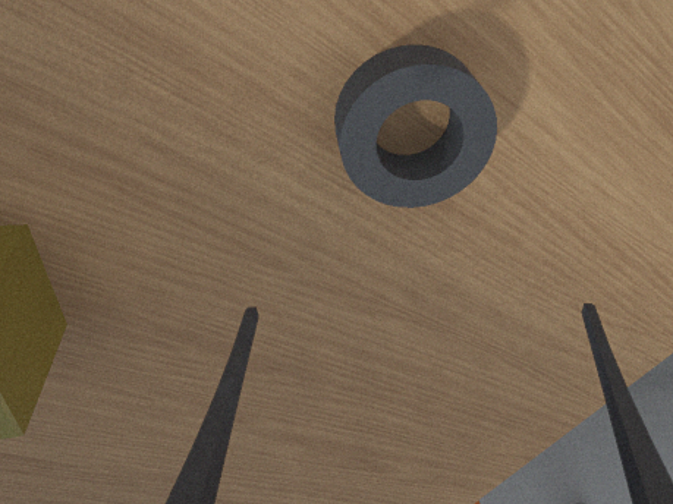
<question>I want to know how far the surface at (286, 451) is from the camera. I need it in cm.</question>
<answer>33.3</answer>
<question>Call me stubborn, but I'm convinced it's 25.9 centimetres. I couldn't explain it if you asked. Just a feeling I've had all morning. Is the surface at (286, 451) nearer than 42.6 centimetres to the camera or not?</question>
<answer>yes</answer>
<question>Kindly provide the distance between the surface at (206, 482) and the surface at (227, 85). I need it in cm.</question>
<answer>12.5</answer>
